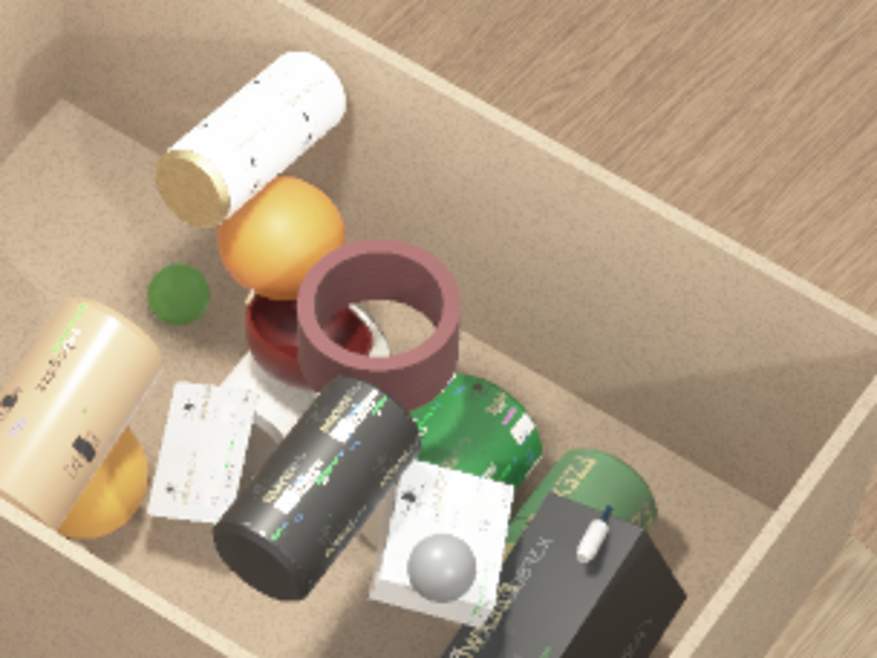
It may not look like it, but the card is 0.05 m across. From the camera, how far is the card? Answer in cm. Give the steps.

Actual size ≈ 5.0 cm, as given
Edge pixels: (162, 443), (241, 461)
Apparent size = √((241 - 162)² + (461 - 443)²) = 81 px
Focal length ≈ 3940 px
Depth = focal length × actual size / apparent size = 3940 × 5.0 / 81 = 243.2 cm
